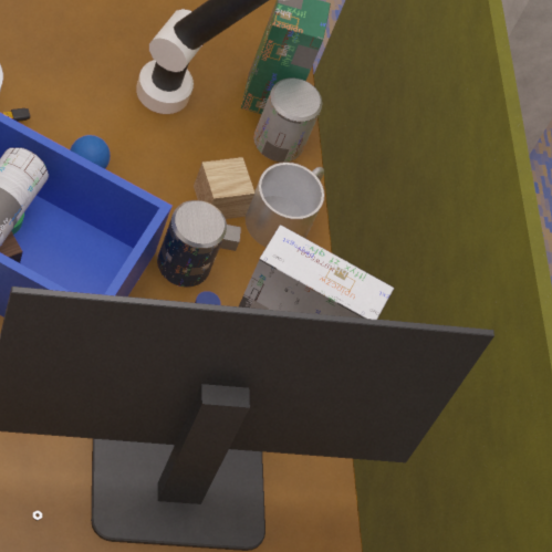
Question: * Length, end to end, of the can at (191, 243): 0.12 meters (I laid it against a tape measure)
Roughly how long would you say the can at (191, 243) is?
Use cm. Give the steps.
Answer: Real size = 12.0 cm (as stated)
Answer: 12.0 cm
